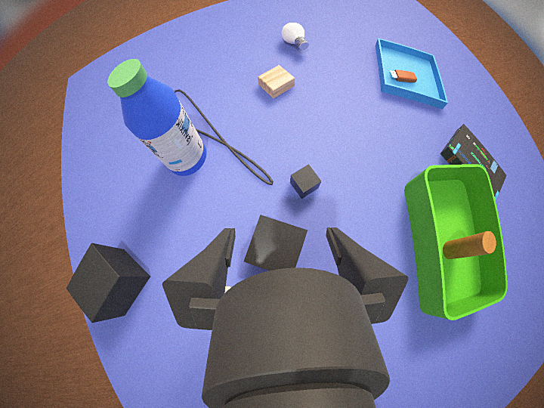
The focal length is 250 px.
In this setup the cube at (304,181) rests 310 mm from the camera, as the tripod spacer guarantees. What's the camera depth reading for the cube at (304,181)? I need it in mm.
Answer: 310 mm.
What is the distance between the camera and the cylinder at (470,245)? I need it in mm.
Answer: 240 mm.
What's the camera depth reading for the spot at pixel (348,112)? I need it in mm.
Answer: 368 mm.
